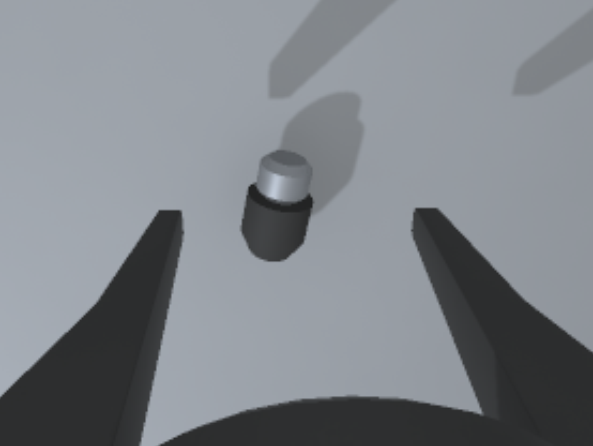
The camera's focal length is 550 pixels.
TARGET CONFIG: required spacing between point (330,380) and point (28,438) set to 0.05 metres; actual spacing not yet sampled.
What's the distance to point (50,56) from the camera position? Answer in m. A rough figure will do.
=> About 0.17 metres
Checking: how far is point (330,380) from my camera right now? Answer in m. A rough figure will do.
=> About 0.25 metres
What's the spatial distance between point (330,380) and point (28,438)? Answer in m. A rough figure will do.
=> About 0.17 metres
